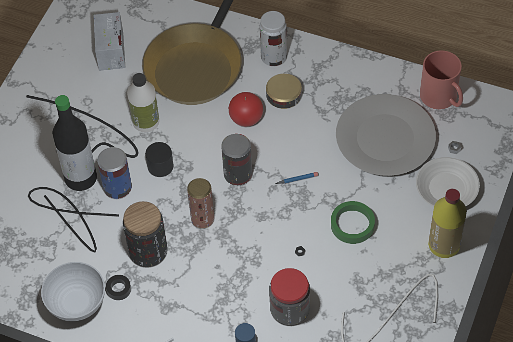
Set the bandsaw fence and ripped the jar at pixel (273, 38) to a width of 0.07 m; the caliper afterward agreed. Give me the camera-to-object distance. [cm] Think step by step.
Real size = 7.0 cm (as stated)
Edges: (260, 38), (286, 38)
Apparent size = 286 - 260 = 26 px
Focal length ~ 1360 px
Distance = focal length * real size / apparent size = 1360 * 7.0 / 26 = 366.2 cm
